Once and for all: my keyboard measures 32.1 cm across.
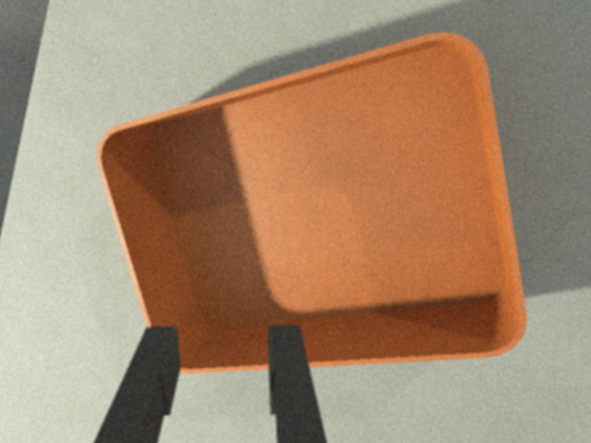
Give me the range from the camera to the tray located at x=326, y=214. Approximately 23.9 cm
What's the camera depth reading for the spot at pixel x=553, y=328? Approximately 23.1 cm
